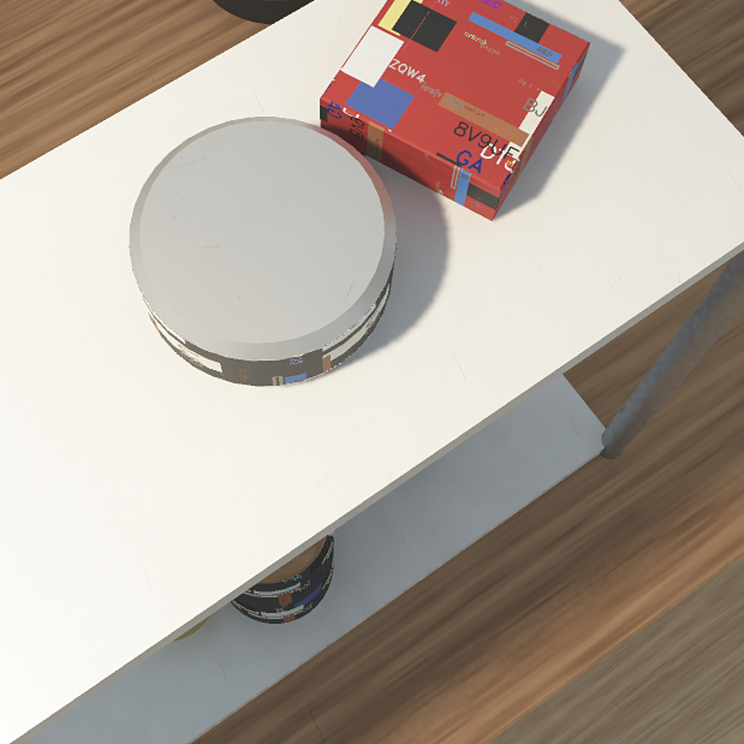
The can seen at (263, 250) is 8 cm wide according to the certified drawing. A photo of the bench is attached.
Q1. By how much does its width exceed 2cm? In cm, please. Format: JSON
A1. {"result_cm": 6}

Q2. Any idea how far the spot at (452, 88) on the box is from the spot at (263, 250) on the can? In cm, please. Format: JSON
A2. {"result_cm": 8.8}

